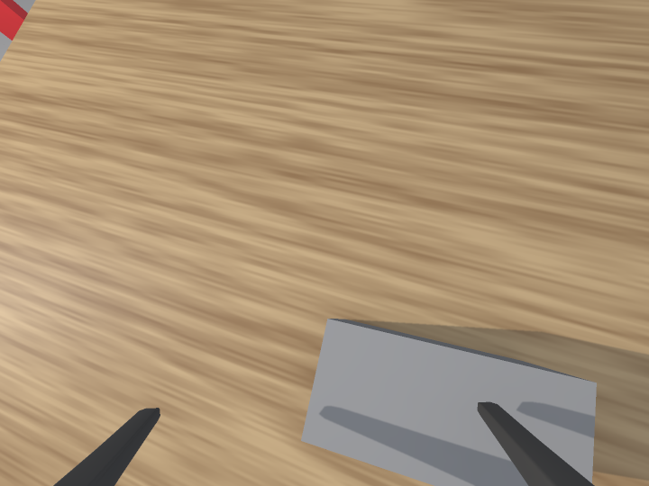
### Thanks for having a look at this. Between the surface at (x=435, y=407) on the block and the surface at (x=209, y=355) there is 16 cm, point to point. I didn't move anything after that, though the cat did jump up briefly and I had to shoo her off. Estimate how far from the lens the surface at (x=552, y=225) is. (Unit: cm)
20.3

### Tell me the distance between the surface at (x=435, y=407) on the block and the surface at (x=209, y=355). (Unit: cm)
16

